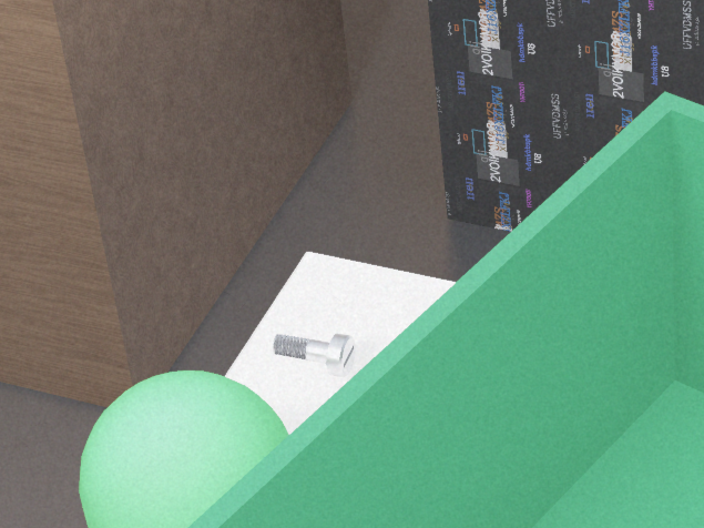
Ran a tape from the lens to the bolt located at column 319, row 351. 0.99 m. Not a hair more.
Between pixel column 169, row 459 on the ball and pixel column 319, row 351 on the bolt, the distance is 0.14 m.
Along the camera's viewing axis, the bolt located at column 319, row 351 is 0.99 m out.
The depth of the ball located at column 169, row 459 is 0.86 m.
